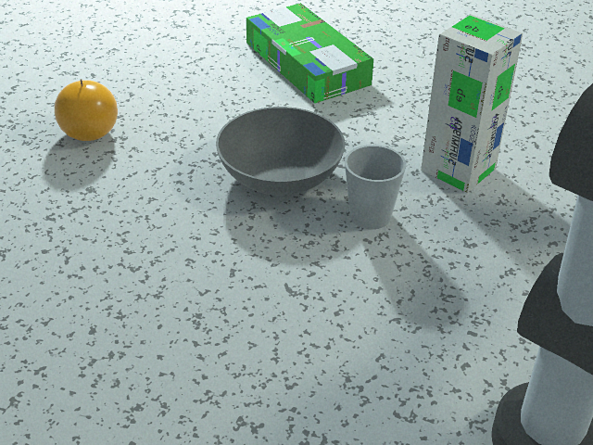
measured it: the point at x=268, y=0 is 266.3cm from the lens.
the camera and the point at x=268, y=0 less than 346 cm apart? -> Yes.
